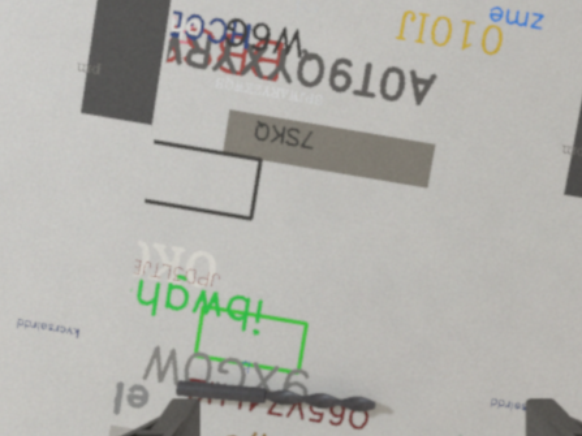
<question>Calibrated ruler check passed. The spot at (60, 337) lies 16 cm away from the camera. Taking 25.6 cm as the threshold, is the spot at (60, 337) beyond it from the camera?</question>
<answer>No</answer>
